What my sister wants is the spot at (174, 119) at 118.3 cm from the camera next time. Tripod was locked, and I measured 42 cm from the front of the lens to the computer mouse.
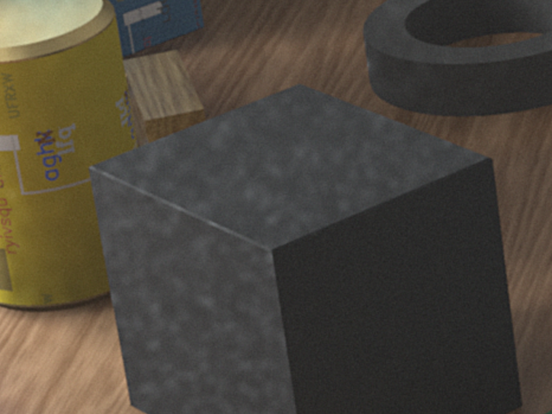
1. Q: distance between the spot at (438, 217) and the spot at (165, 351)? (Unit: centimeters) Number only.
11.6
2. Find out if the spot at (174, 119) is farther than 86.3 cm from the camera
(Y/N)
Y
